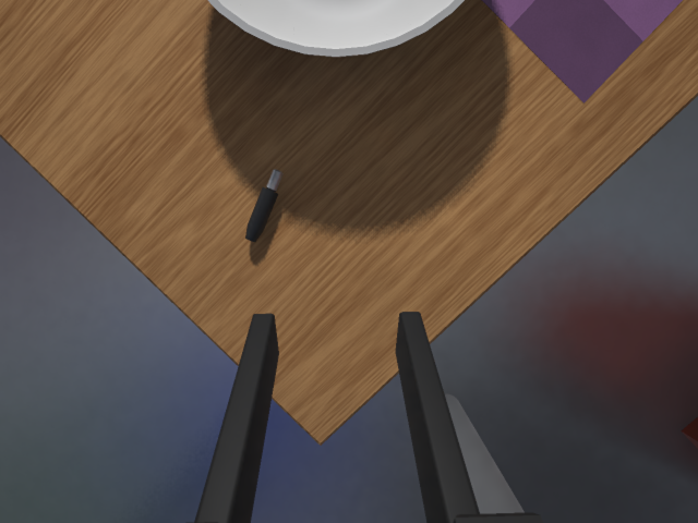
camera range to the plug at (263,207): 8 inches
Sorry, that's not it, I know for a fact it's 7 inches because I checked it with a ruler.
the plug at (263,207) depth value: 7 inches
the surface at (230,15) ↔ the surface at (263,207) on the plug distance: 3 inches
